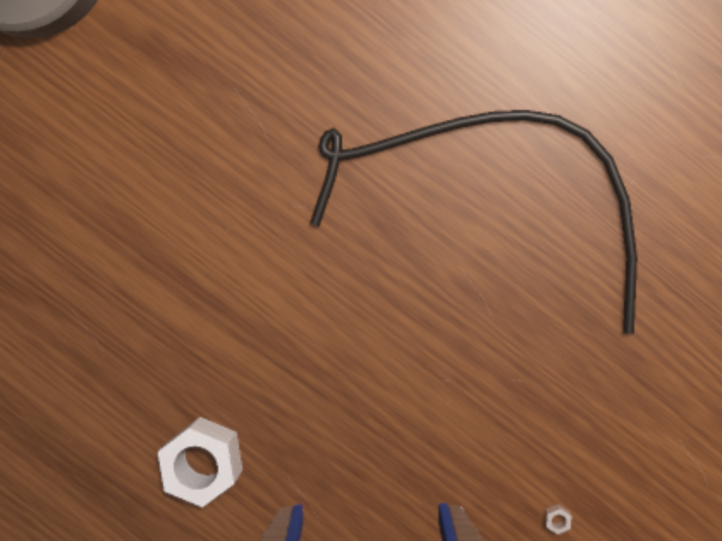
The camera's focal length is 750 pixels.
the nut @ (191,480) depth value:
41.4 centimetres
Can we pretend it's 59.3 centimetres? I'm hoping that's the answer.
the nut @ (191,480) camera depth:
41.4 centimetres
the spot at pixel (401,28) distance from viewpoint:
39.1 centimetres
